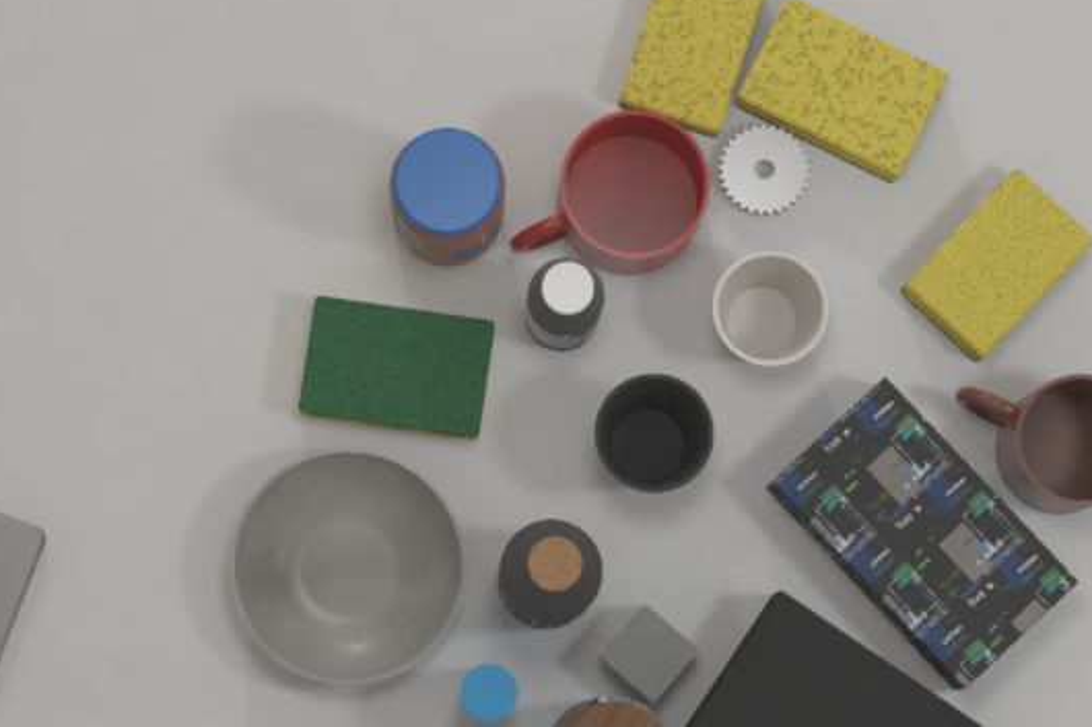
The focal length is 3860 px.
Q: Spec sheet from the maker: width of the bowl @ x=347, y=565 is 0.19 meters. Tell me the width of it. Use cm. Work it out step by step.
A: Actual size = 19.0 cm (your figure)
Answer: 19.0 cm
